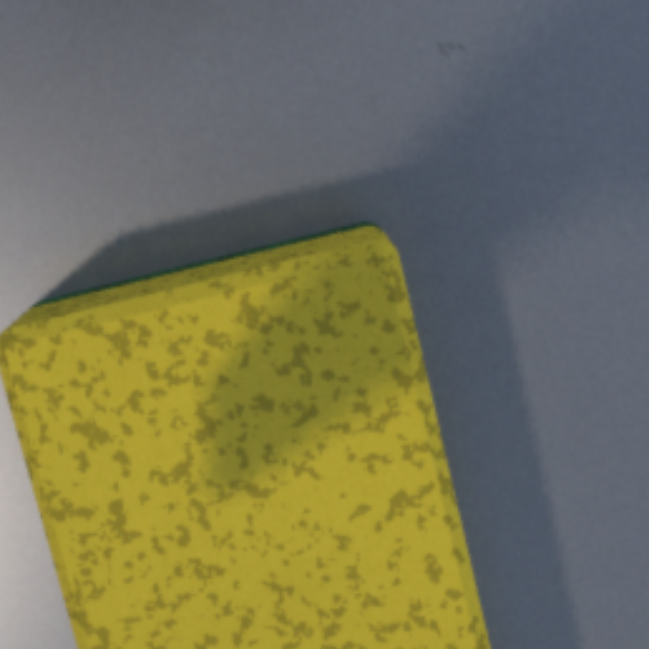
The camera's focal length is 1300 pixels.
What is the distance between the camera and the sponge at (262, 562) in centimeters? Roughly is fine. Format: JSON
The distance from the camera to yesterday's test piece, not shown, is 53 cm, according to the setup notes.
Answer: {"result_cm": 18}
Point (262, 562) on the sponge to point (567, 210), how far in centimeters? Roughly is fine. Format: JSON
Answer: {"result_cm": 7}
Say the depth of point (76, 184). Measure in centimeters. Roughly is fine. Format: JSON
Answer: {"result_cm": 20}
